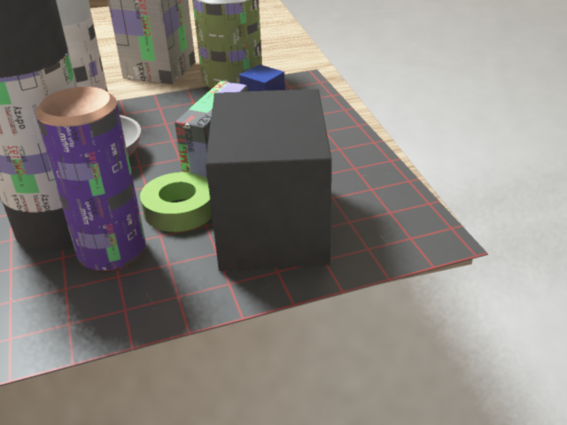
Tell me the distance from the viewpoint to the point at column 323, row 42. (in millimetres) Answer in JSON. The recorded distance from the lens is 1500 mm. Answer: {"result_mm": 1500}
